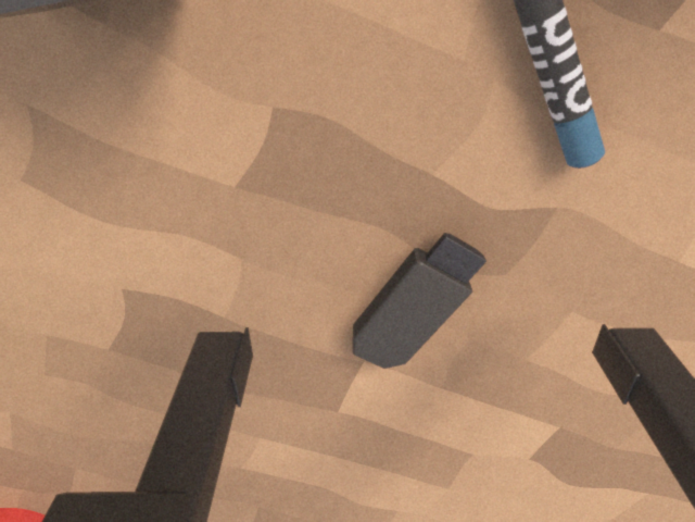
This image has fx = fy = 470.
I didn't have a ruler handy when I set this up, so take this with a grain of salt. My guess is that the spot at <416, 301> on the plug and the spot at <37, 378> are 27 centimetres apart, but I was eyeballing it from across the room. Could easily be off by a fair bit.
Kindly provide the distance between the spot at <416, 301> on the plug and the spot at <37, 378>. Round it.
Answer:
Approx. 13 centimetres
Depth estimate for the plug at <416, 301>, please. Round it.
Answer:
Approx. 13 centimetres
